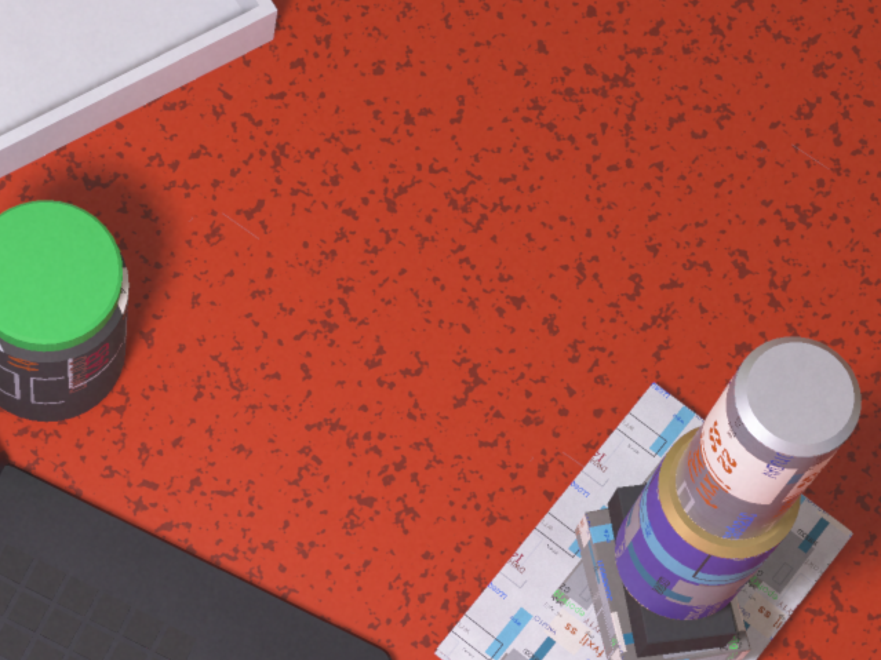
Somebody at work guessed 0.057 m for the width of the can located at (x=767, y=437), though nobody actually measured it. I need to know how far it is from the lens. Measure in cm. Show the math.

True size ~ 5.1 cm
Edge pixels: (719, 400), (814, 476)
Size in the image = sqrt((814 - 719)**2 + (476 - 400)**2) = 122 px
Focal length ~ 2850 px
Depth = focal length * true size / size in the image = 2850 * 5.1 / 122 = 119.1 cm
